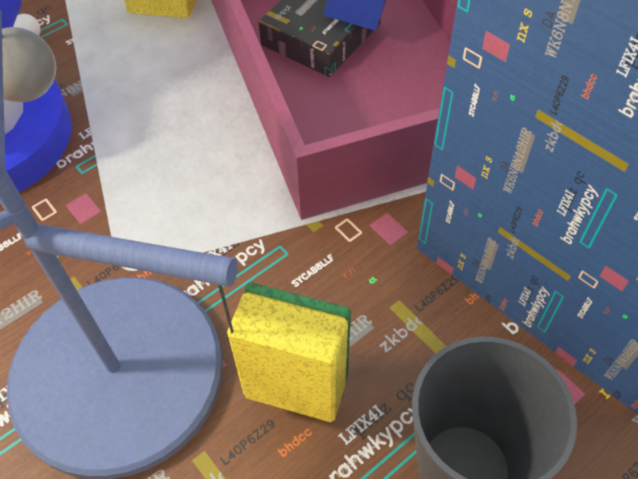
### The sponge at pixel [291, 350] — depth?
The depth is 383 mm.

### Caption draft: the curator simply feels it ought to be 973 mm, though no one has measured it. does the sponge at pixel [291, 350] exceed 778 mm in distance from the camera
no

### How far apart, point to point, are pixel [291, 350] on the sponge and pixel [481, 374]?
approx 117 mm

